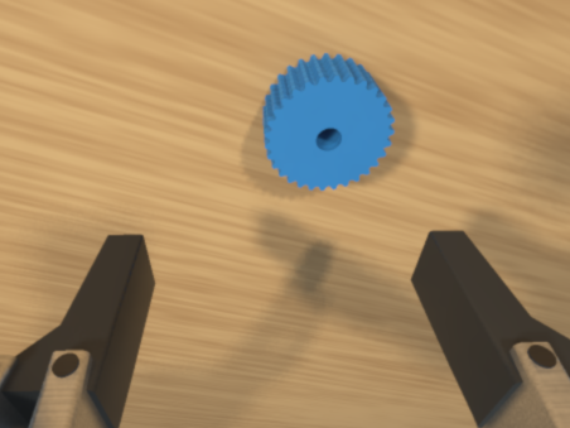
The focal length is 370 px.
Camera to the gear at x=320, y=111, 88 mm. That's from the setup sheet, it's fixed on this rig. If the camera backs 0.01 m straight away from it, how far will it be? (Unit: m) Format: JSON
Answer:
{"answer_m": 0.098}
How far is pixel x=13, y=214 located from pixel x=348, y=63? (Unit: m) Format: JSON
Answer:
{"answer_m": 0.115}
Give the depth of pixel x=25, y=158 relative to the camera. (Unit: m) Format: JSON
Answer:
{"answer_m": 0.105}
